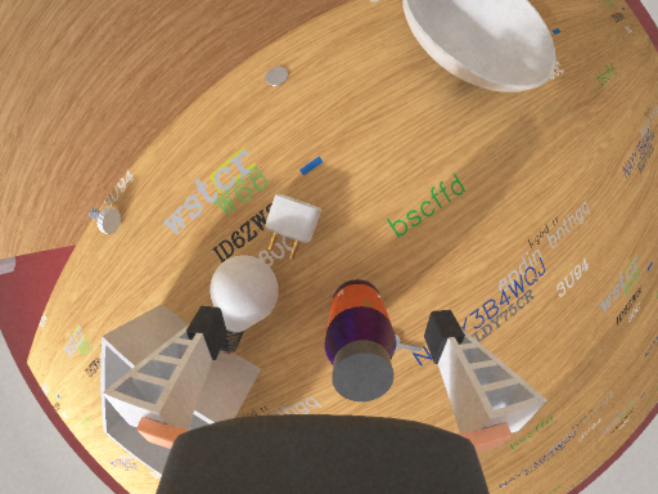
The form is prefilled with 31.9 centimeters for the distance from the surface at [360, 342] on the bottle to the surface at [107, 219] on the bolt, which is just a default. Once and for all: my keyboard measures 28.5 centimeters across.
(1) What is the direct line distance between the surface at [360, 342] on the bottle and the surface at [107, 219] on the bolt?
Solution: 27.4 centimeters.
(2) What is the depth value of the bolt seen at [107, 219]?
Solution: 21.2 centimeters.
